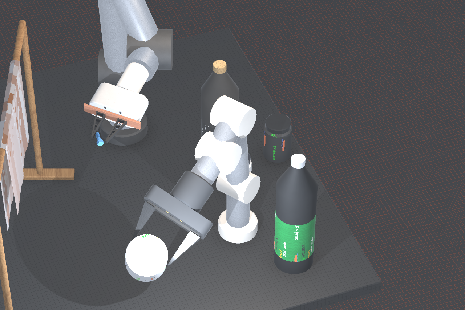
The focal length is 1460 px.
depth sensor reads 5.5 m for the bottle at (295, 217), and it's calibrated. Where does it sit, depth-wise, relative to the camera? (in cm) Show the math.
Distance from the camera ≈ 550.0 cm (given)
So the depth is 550.0 cm.
